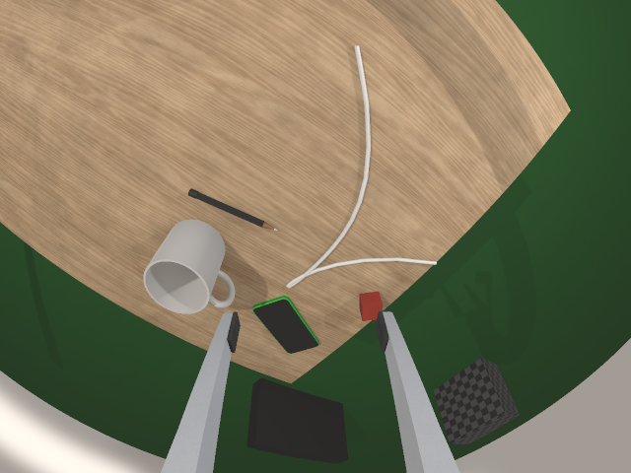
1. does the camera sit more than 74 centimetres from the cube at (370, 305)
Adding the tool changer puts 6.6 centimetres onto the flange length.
no
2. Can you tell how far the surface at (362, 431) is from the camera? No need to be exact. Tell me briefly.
Approximately 229 centimetres.
